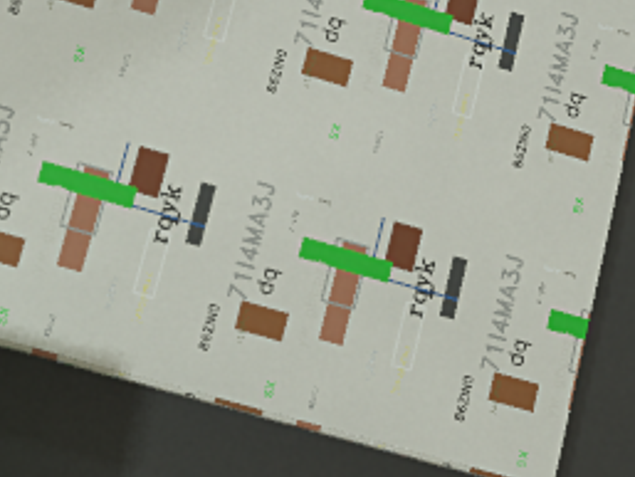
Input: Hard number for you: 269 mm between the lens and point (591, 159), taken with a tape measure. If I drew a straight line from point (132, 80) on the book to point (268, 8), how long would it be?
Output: 31 mm.
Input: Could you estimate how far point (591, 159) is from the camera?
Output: 269 mm.
